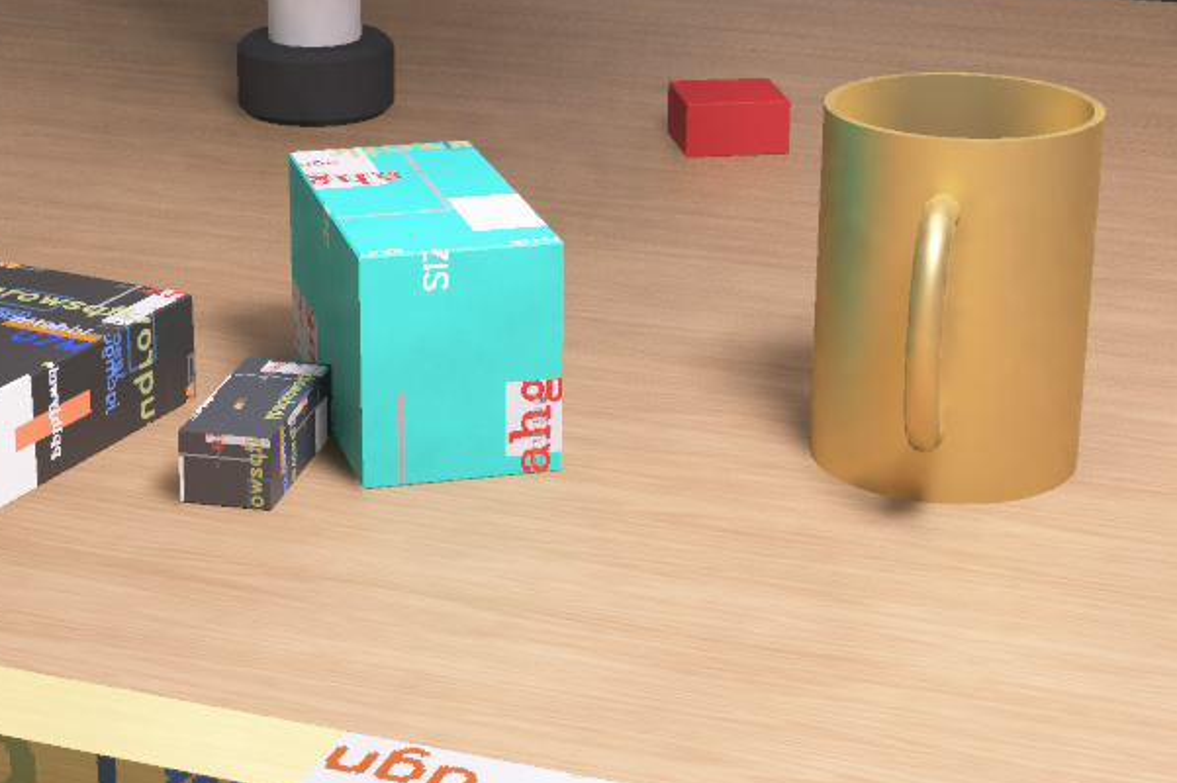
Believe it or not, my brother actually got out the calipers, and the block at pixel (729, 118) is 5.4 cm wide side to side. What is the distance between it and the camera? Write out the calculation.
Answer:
Physical span = 5.4 cm (from the question)
Opposite edges: (668, 119), (789, 115)
Span in pixels = √((789 - 668)² + (119 - 115)²) = 121 px
Focal length ≈ 2620 px
Distance from the camera = focal length × physical span / span in pixels = 2620 × 5.4 / 121 = 116.9 cm
